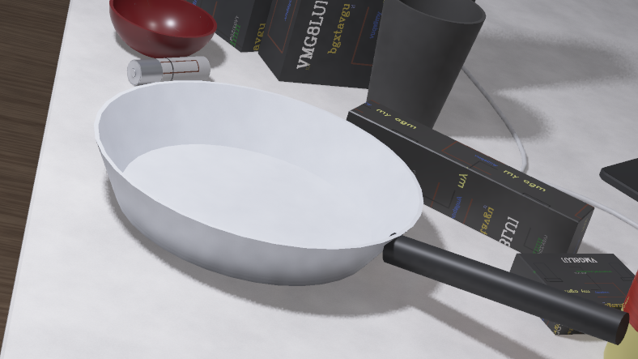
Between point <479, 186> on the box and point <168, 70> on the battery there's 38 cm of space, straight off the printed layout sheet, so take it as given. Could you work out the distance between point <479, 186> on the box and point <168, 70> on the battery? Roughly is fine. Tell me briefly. It comes to 38 cm.
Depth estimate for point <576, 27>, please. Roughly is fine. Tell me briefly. Depth: 227 cm.
